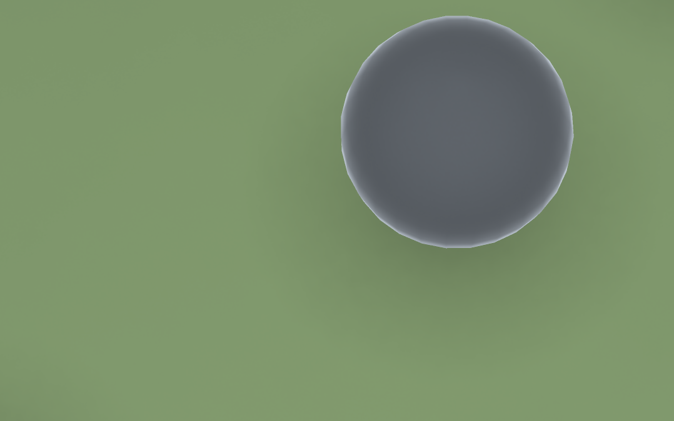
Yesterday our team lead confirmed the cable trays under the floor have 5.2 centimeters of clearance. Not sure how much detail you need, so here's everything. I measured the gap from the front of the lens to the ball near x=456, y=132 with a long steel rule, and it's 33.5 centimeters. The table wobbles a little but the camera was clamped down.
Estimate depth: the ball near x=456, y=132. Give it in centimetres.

33.5

